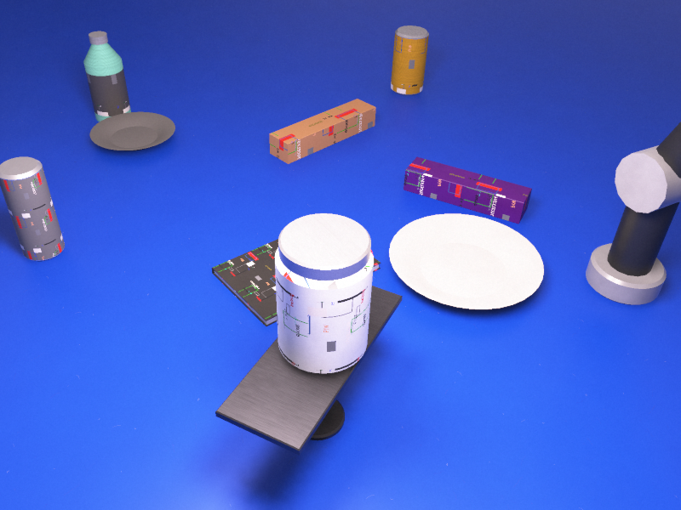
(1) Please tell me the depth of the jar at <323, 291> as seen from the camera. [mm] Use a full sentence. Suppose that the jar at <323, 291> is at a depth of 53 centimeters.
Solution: The jar at <323, 291> has a depth from the camera of 530 millimetres.
